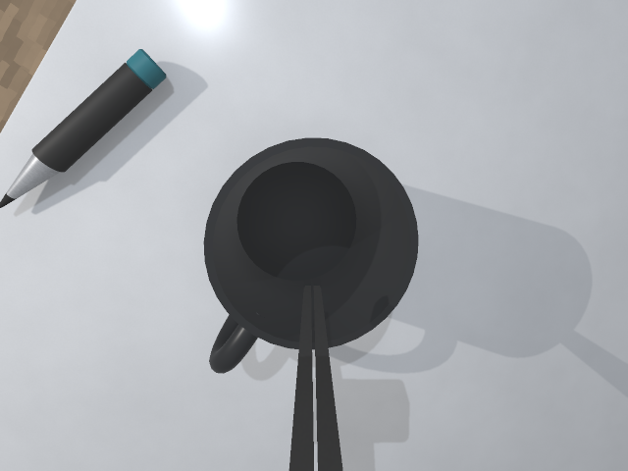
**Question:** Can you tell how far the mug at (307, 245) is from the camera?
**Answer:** 0.19 meters

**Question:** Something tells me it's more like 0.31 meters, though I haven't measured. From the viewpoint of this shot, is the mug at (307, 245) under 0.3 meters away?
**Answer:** yep

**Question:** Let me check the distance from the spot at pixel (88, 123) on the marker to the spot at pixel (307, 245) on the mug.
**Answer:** 0.13 meters

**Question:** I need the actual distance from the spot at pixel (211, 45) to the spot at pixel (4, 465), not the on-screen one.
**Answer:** 0.28 meters

